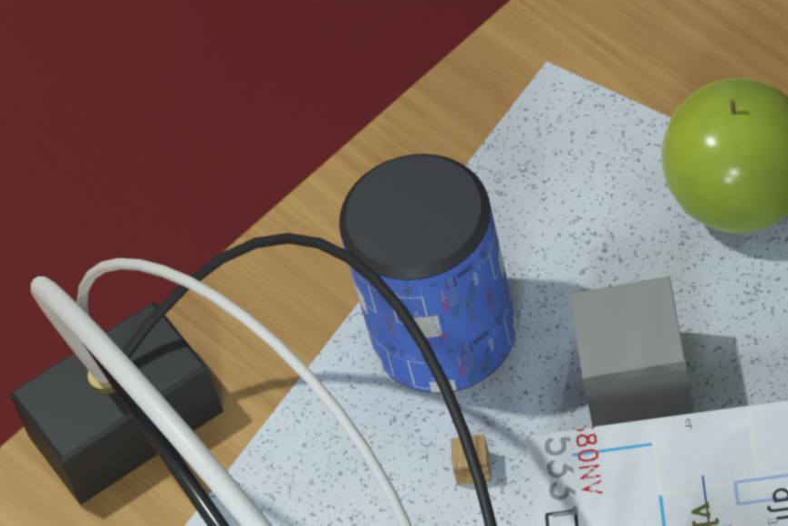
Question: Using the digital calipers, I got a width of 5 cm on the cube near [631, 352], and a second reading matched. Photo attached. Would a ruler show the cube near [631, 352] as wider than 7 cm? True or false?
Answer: False.

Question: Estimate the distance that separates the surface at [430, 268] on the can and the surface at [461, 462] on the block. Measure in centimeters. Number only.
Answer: 11

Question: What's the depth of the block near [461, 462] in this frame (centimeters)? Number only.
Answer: 174

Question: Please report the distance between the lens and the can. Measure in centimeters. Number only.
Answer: 170

